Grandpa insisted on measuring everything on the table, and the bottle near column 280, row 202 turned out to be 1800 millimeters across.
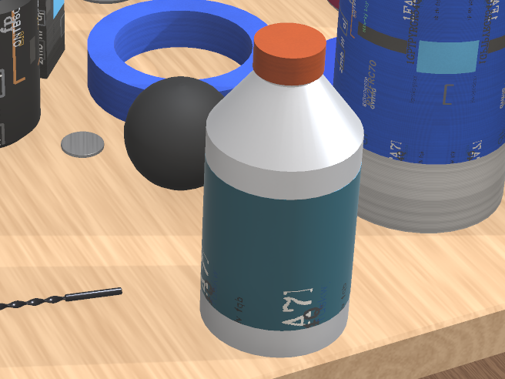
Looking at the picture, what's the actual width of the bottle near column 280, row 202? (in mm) It looks closer to 65 millimeters, so I'd double-check that 1800 millimeters.
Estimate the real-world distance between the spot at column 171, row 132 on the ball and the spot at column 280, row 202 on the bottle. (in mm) Looks like 127 millimeters.
